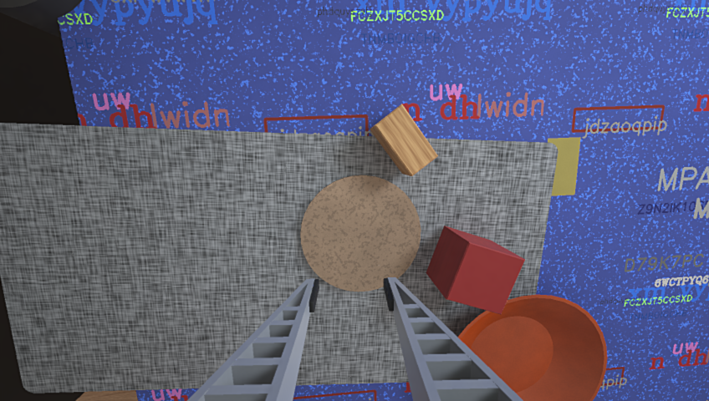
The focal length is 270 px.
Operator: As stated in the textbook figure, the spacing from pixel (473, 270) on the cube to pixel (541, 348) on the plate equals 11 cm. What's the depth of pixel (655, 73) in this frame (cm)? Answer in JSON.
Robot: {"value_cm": 16.8}
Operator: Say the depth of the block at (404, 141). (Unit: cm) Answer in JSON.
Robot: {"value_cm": 14.1}
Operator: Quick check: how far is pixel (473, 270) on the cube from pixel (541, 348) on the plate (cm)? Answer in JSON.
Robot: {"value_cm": 11}
